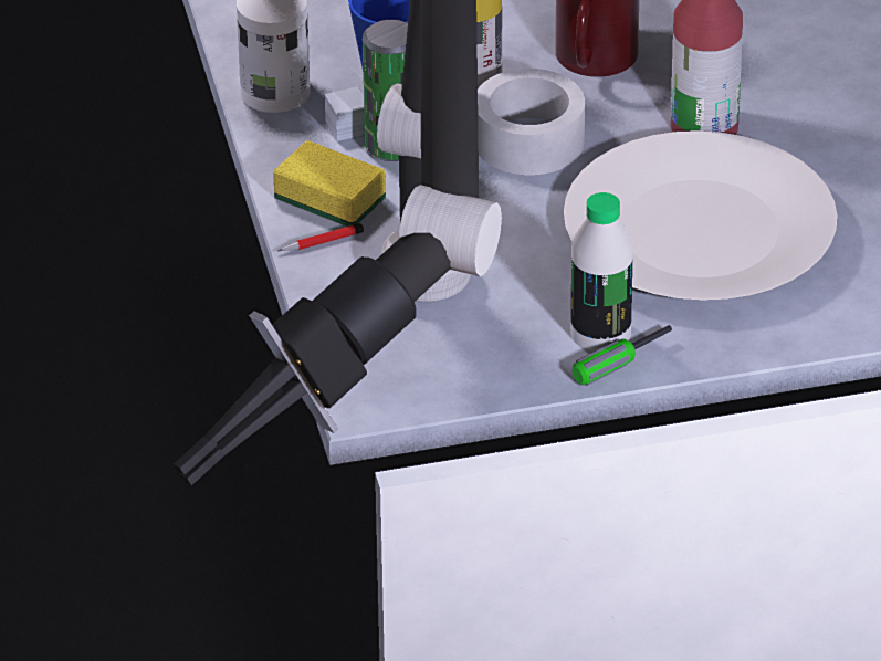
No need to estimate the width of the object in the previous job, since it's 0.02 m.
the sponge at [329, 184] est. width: 0.07 m
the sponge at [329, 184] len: 0.1 m
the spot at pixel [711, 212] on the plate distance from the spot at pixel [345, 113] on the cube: 0.37 m
